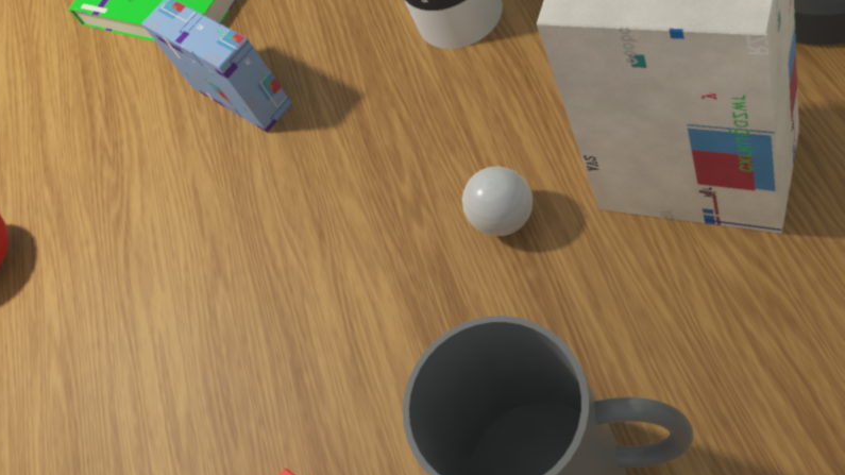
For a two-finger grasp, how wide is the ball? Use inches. 1.5 in
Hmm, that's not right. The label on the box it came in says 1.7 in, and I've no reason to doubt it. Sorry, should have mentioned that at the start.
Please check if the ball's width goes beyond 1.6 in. yep
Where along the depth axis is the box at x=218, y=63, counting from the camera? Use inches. 29.5 in
